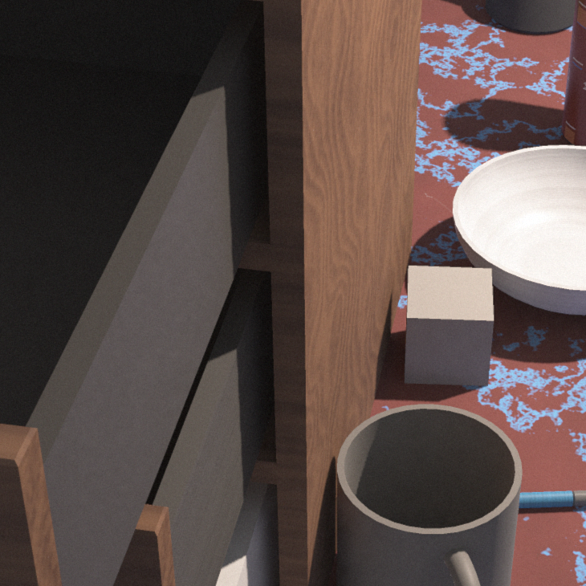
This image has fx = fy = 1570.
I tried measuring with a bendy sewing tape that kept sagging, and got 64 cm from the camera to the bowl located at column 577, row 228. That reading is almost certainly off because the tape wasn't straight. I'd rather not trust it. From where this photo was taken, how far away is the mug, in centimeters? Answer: 64.7
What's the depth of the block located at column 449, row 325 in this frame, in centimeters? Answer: 80
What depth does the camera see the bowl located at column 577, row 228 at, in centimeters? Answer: 93.4
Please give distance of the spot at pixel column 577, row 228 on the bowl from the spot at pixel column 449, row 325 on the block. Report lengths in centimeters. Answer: 16.5
